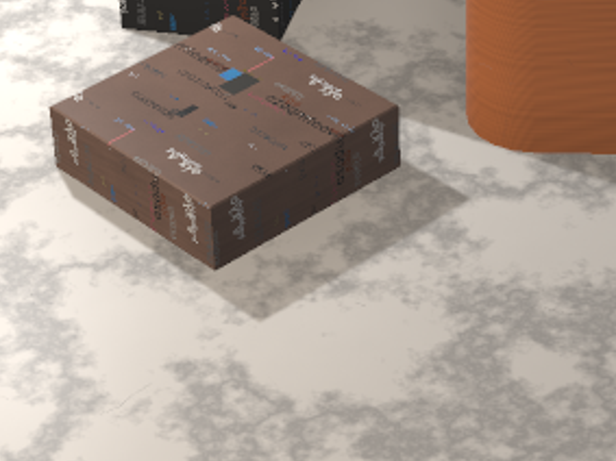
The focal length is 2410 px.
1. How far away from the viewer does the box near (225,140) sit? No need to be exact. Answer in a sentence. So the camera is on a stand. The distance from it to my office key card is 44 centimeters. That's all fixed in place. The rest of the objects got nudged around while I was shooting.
Relative to the camera, the box near (225,140) sits at a depth of 96 centimeters.
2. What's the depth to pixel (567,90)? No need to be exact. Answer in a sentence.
In camera coordinates, pixel (567,90) has a depth of 98 centimeters.
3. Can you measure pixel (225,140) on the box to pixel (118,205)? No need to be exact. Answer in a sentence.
From pixel (225,140) on the box to pixel (118,205) it is 5 centimeters.
